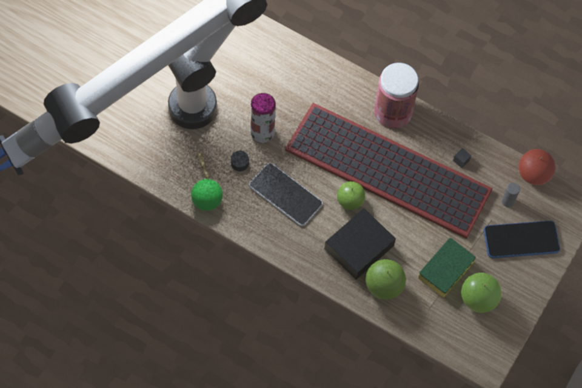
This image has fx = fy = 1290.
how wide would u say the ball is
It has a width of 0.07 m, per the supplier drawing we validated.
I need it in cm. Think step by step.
True span ≈ 7.0 cm (from the question)
Answer: 7.0 cm
